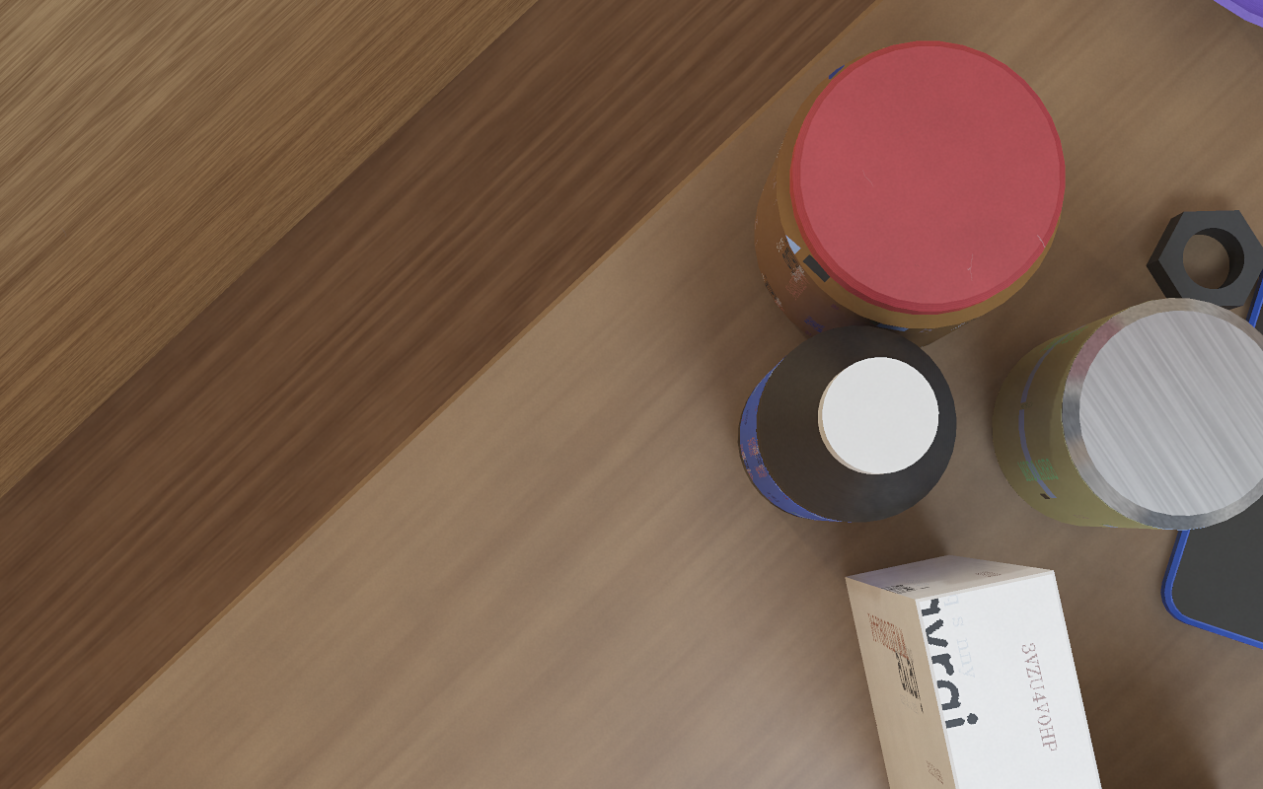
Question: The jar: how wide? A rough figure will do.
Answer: 0.08 m

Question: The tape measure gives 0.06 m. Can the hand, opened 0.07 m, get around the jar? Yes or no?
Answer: yes

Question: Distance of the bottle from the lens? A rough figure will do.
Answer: 0.38 m

